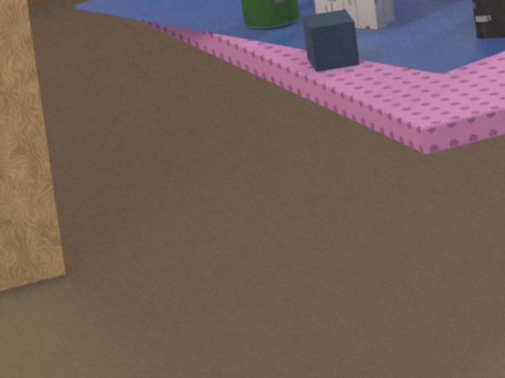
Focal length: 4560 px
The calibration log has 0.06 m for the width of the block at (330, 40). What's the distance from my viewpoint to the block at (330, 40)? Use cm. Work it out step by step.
Actual size ≈ 6.0 cm, as given
Opposite edges: (305, 43), (356, 37)
Size in the image = √((356 − 305)² + (43 − 37)²) = 51 px
Depth = focal length × actual size / size in the image = 4560 × 6.0 / 51 = 536.5 cm
